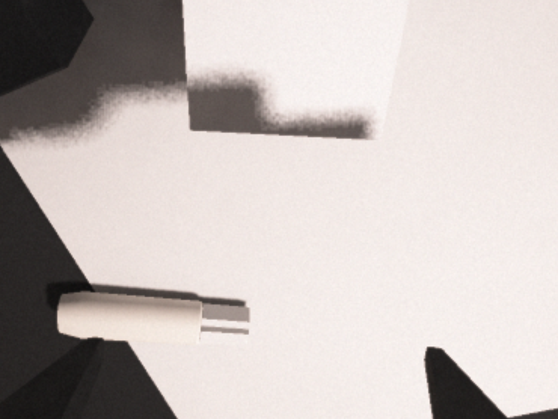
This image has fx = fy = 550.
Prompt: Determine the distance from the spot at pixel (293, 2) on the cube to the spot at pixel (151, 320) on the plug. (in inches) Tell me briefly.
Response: Just about 4.3 inches.

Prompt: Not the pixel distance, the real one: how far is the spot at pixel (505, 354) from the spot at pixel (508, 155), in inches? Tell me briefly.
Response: It comes to 3.7 inches.

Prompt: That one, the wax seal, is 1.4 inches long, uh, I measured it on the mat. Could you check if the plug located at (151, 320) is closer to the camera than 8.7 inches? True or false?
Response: true

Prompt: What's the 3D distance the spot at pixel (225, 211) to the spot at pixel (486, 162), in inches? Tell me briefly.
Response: I'd say 2.9 inches.

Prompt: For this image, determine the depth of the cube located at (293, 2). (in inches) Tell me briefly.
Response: Close to 3.6 inches.

